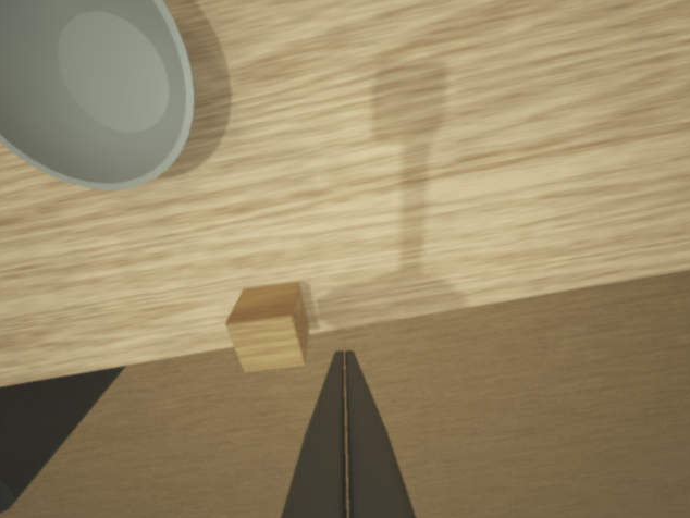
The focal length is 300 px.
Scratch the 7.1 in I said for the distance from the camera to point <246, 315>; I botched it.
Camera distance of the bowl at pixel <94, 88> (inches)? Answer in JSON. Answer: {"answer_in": 5.7}
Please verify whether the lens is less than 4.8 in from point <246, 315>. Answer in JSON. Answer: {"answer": false}
